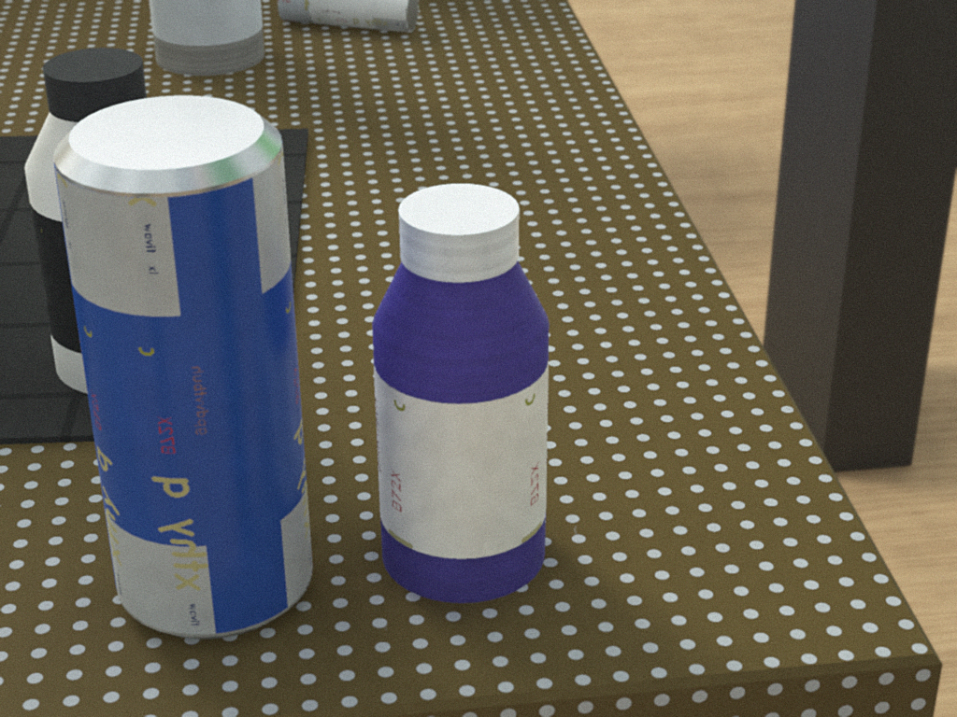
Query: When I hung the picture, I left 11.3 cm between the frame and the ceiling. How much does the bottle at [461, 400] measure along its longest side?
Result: 11.3 cm
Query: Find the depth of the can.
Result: 38.7 cm
